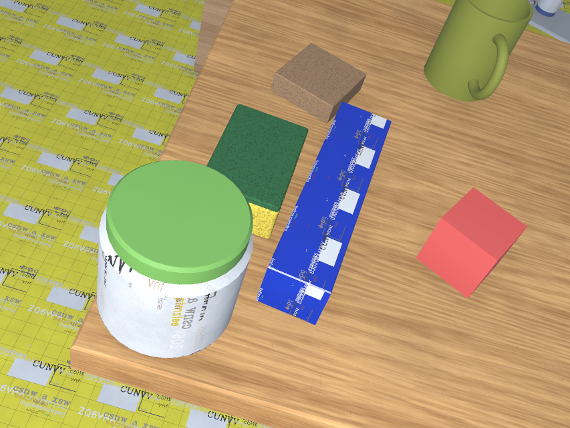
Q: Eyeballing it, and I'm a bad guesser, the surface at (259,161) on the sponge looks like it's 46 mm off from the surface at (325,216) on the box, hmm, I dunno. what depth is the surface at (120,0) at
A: 2197 mm.
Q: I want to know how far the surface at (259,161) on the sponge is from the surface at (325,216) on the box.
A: 66 mm.
